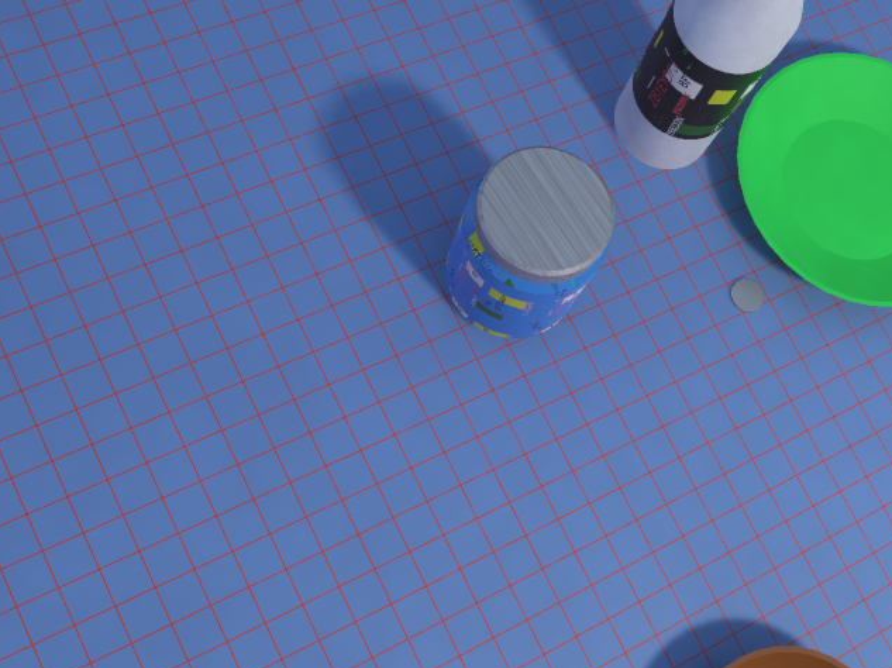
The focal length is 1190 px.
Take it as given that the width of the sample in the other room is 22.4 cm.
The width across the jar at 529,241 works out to 7 cm.
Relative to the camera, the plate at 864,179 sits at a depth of 73.4 cm.
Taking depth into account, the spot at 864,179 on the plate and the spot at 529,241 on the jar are 26.6 cm apart.
